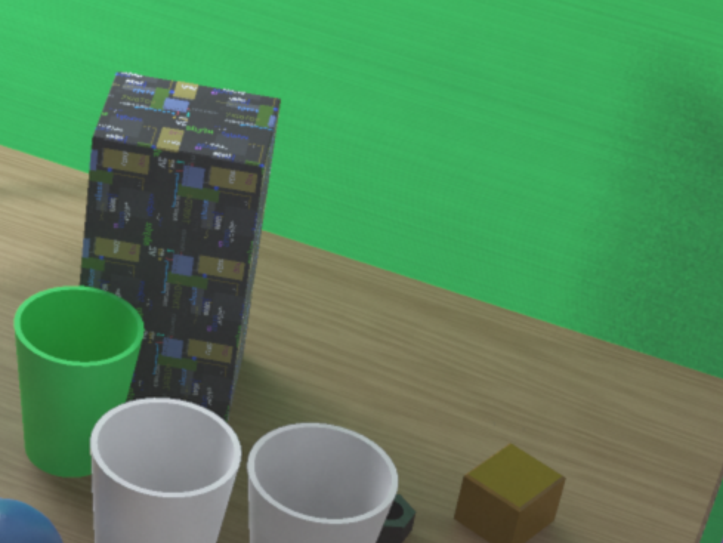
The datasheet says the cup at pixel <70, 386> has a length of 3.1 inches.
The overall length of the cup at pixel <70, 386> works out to 3.1 inches.
